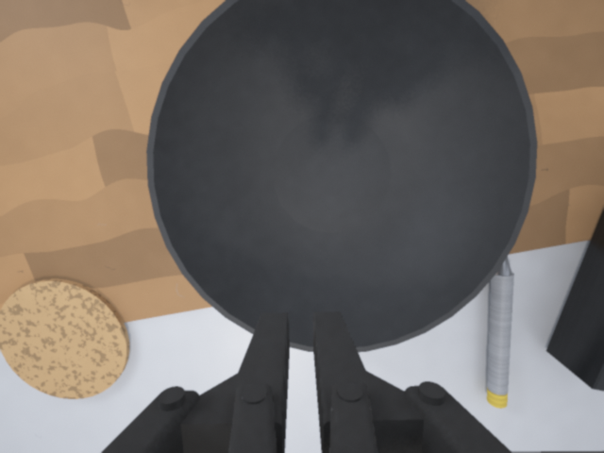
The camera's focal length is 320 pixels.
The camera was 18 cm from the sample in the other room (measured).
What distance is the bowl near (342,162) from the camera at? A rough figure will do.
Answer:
19 cm
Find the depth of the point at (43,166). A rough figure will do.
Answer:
20 cm
